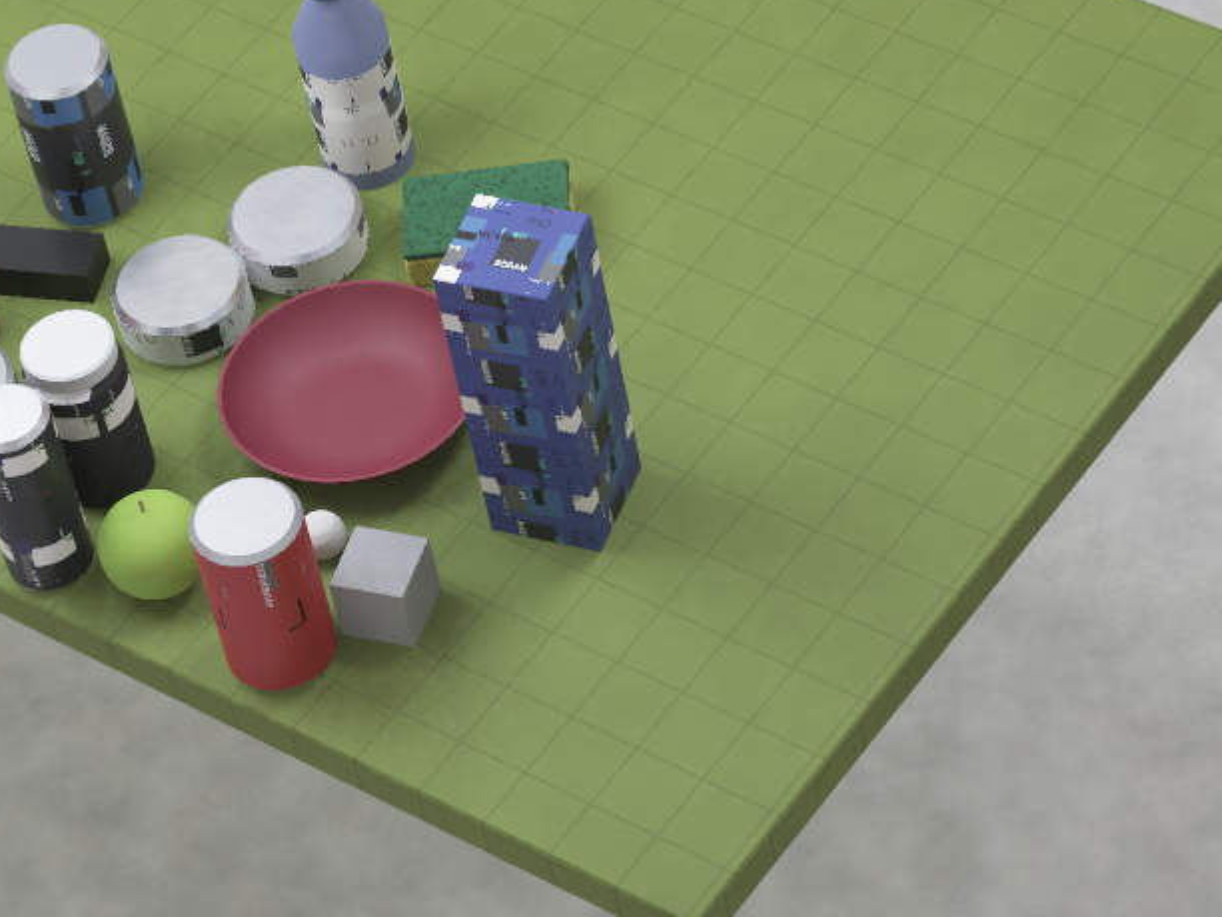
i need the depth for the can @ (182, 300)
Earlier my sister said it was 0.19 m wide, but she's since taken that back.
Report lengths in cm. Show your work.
Physical size ≈ 8.4 cm
Edges: (116, 318), (248, 282)
Apparent size = sqrt((248 - 116)^2 + (318 - 282)^2) = 137 px
Focal length ≈ 5530 px
Depth = focal length * physical size / apparent size = 5530 * 8.4 / 137 = 339.1 cm
